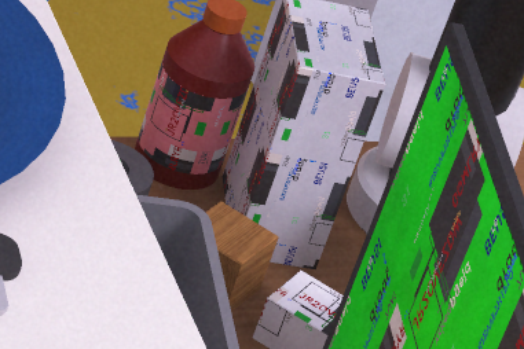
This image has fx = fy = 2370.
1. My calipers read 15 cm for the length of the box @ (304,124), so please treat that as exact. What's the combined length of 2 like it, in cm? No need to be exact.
30 cm
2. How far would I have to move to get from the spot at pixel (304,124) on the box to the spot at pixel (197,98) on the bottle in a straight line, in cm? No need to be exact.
9 cm
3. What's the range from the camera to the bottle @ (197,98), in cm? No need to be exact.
152 cm
